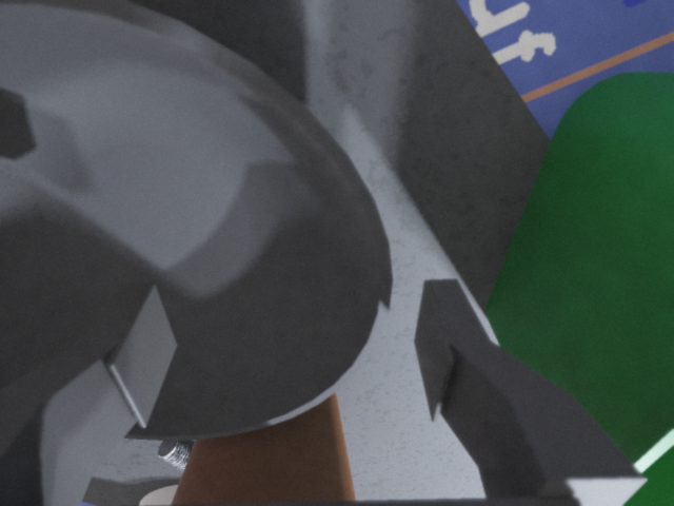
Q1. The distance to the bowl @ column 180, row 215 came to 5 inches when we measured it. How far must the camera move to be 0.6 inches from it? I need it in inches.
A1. 4.4 inches

